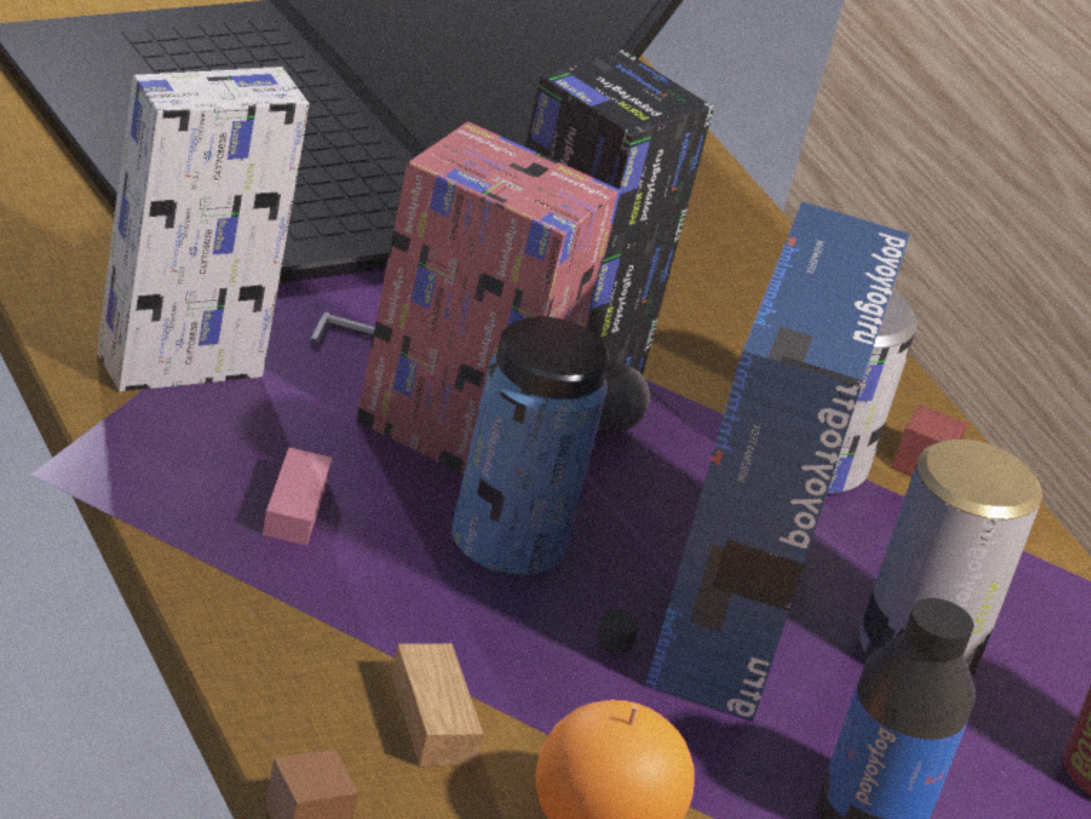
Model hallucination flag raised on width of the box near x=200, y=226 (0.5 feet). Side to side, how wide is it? Looks like 0.3 feet.
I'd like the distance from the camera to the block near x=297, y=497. Depth: 5 feet.
